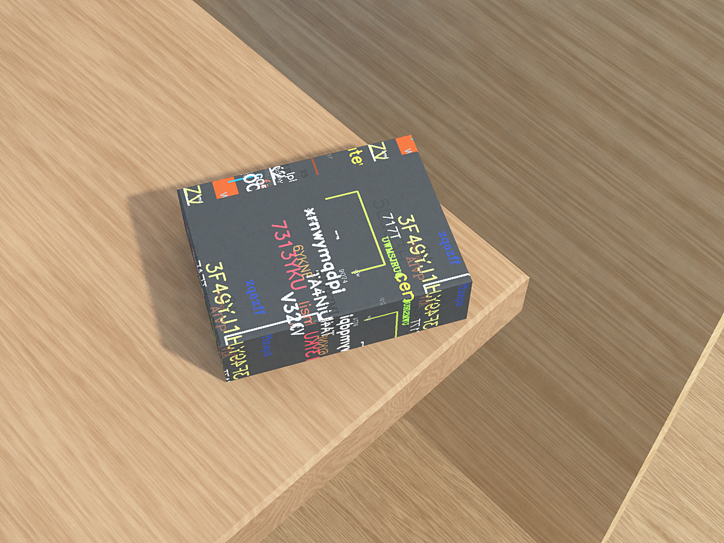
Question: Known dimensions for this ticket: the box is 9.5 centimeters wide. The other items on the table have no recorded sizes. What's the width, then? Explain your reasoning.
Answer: Physical size ≈ 9.5 cm (as stated)
No estimate is needed, so the answer is 9.5 cm.
